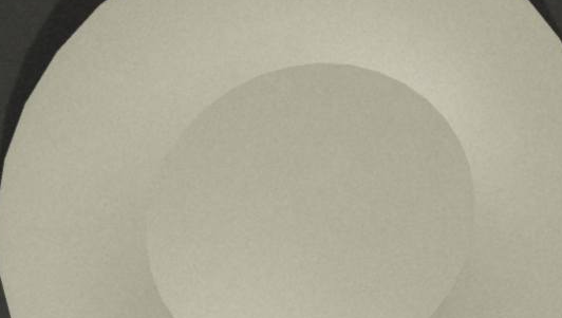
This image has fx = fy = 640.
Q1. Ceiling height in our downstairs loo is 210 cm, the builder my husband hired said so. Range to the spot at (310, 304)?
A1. Depth: 27.1 cm.

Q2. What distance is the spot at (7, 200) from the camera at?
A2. The spot at (7, 200) sits about 22.6 cm away.

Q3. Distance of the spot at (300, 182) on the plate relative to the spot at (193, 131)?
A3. 4.7 cm or so.

